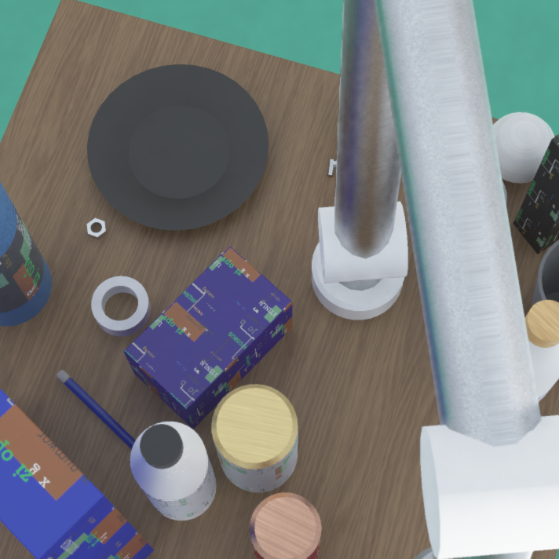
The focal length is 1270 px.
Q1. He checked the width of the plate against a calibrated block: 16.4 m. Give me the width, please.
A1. About 16.4 cm, going by the photo. Is 16.4 m a typo?

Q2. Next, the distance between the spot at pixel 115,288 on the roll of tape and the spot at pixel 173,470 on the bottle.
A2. They're about 24.5 cm apart.

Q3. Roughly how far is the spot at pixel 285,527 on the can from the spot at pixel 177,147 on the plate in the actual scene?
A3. Roughly 39.9 cm.

